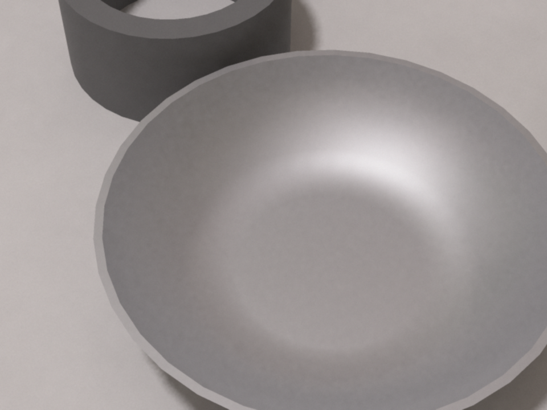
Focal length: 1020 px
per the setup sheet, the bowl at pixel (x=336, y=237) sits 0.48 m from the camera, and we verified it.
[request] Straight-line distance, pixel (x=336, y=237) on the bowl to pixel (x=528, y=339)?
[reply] 0.109 m
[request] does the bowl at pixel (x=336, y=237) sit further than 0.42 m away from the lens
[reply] Yes
